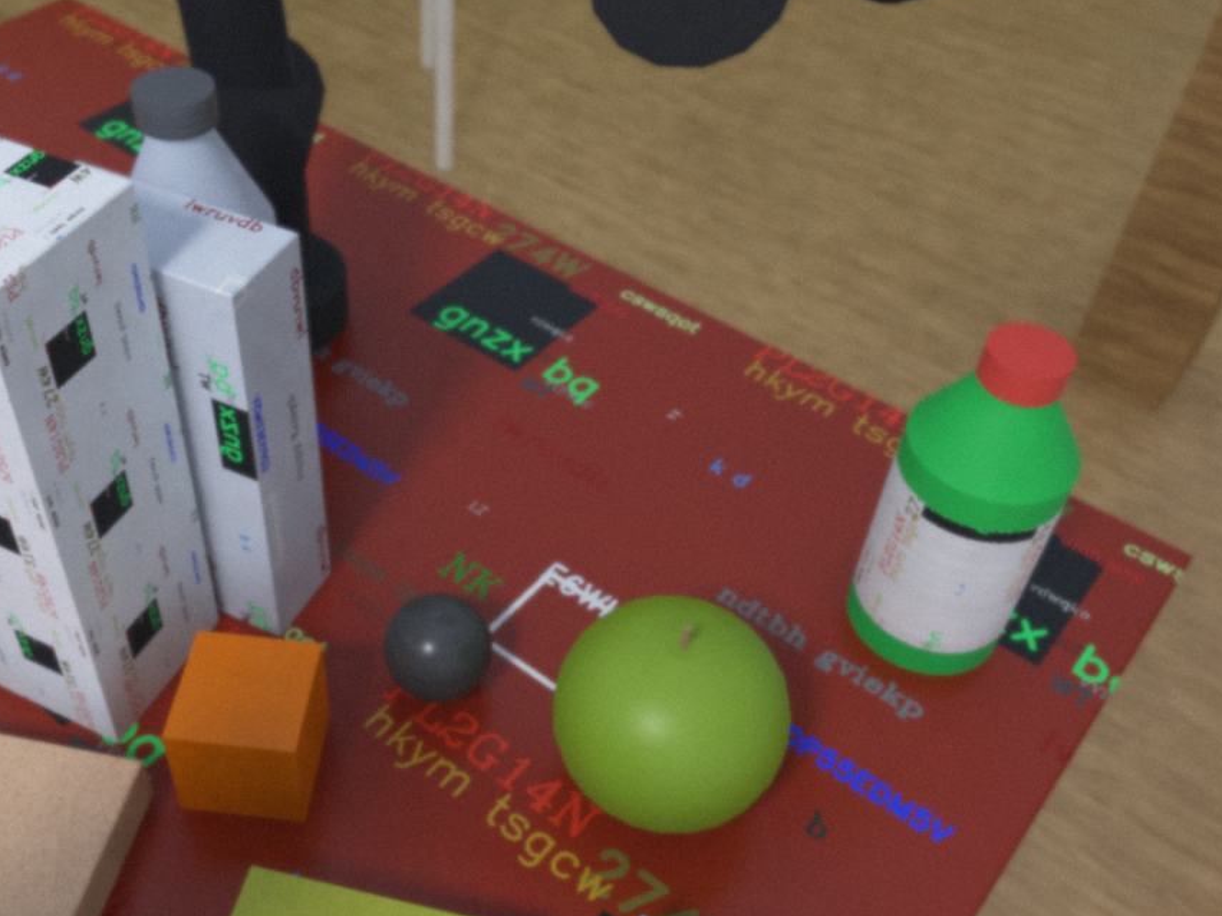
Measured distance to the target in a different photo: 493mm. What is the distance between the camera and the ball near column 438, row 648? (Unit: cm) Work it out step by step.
Actual size ≈ 4.1 cm
Opposite edges: (384, 647), (491, 647)
Apparent size = 491 - 384 = 107 px
Focal length ≈ 1320 px
Depth = focal length · actual size / apparent size = 1320 · 4.1 / 107 = 50.6 cm
